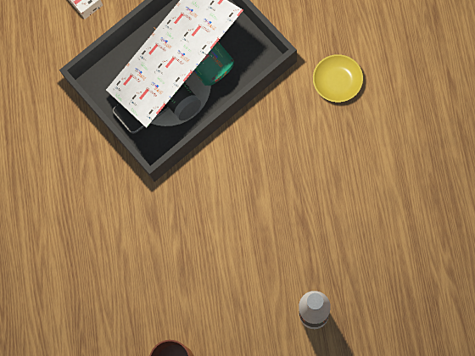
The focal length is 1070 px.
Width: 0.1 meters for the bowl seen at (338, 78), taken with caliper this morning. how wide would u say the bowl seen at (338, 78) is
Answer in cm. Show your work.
True size = 10.0 cm (your figure)
So the width is 10.0 cm.
